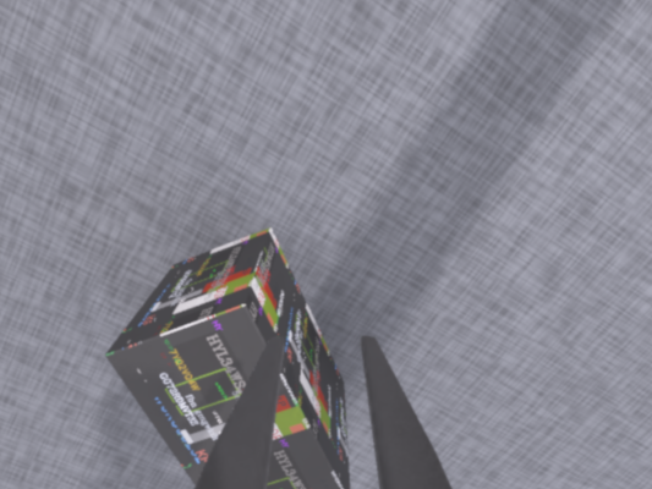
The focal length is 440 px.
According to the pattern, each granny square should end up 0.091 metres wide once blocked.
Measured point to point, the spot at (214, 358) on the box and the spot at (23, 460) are 0.256 metres apart.
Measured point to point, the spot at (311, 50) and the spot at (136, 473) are 0.33 metres apart.
